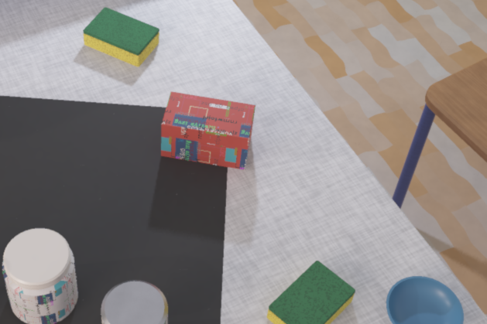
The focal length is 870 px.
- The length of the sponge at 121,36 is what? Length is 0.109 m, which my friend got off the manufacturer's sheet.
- 0.109 m.
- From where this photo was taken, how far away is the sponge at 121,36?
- The camera is 1.358 m from the sponge at 121,36.
